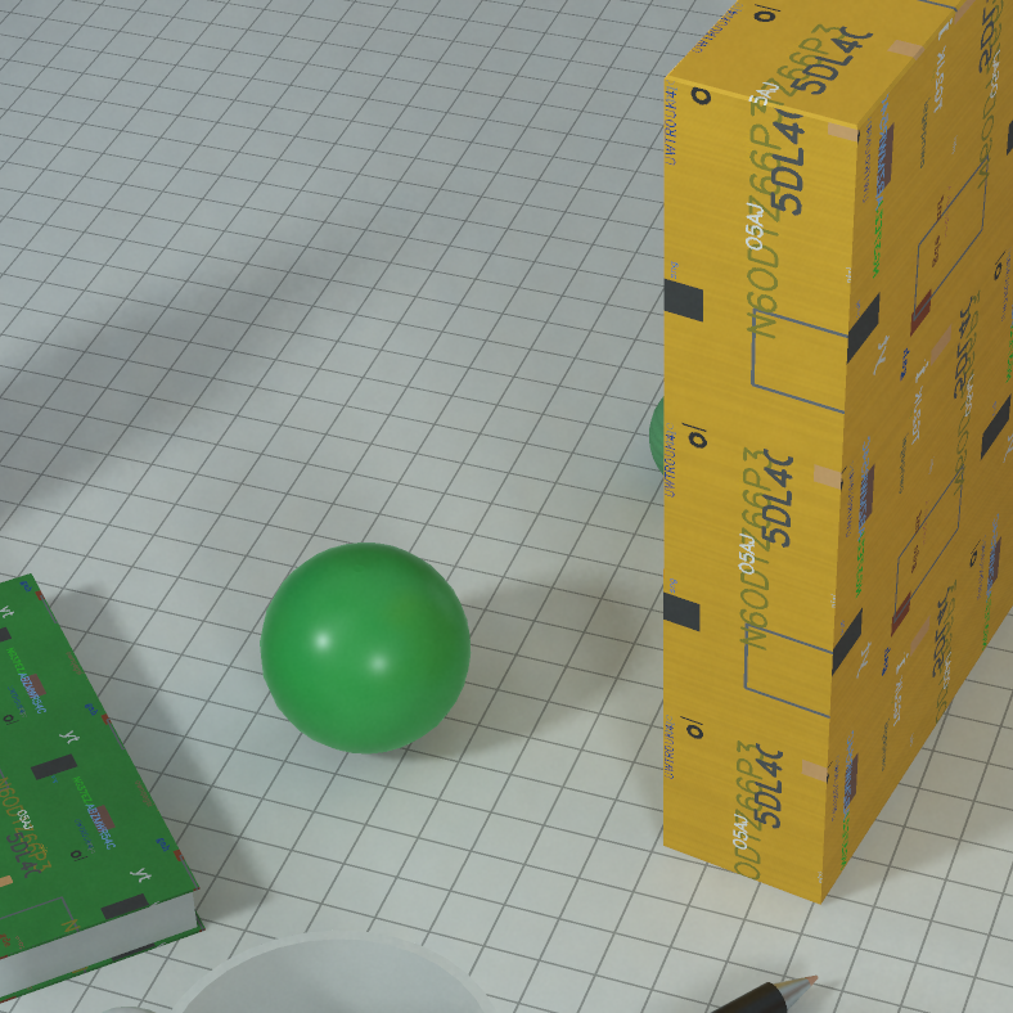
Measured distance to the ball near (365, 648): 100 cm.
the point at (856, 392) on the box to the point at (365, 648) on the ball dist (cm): 21
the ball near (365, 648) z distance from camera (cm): 100
